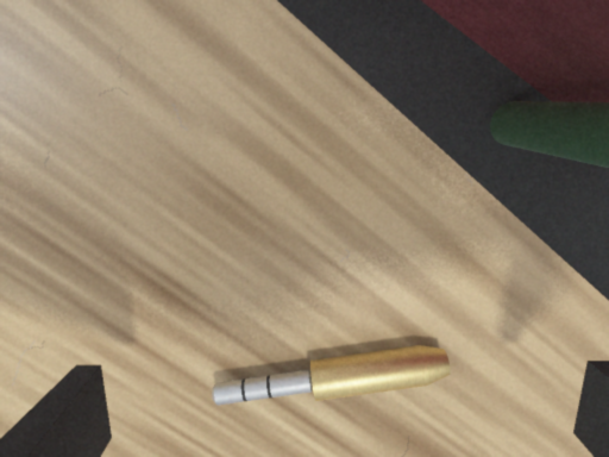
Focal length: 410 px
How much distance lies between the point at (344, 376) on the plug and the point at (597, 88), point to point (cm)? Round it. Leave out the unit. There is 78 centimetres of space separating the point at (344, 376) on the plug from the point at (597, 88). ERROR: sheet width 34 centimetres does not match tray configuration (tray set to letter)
78
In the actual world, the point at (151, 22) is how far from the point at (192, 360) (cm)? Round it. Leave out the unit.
9
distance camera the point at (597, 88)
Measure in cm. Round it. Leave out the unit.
68
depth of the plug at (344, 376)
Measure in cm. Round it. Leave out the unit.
12
